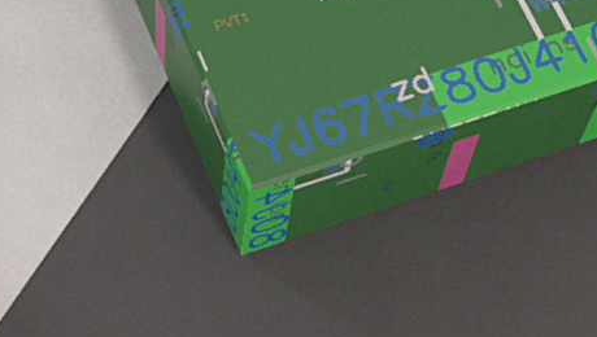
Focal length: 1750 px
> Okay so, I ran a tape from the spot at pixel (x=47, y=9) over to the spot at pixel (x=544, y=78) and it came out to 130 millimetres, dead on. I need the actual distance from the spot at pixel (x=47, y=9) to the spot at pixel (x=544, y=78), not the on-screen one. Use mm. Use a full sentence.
The vector from the spot at pixel (x=47, y=9) to the spot at pixel (x=544, y=78) has a length of 130 millimetres.
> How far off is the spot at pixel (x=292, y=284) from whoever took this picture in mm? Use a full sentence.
The spot at pixel (x=292, y=284) has a depth from the camera of 420 millimetres.
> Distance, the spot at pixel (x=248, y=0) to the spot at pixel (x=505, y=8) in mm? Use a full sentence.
The distance from the spot at pixel (x=248, y=0) to the spot at pixel (x=505, y=8) is 61 millimetres.
